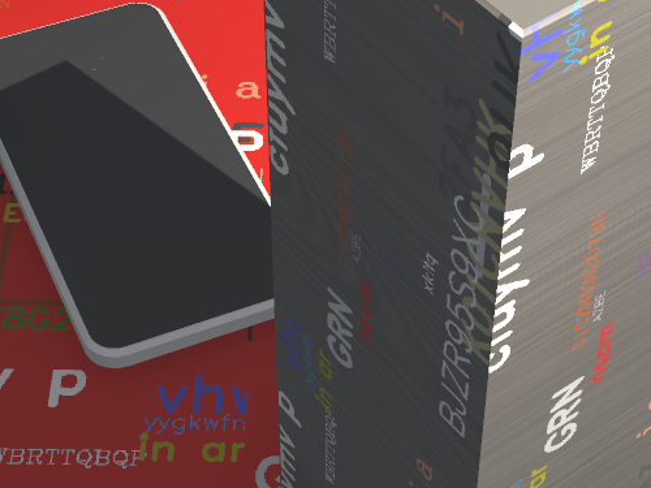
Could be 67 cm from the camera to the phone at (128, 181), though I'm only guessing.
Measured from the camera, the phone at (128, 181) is 57 cm away.
